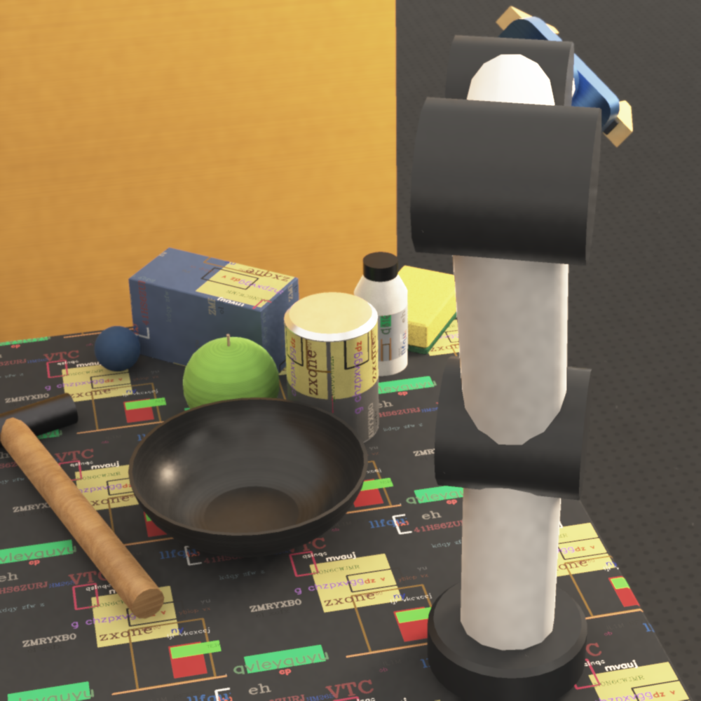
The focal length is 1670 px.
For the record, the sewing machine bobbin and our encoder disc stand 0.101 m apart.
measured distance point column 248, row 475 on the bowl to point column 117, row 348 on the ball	0.198 m
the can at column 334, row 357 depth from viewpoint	1.302 m
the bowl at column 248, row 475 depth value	1.316 m
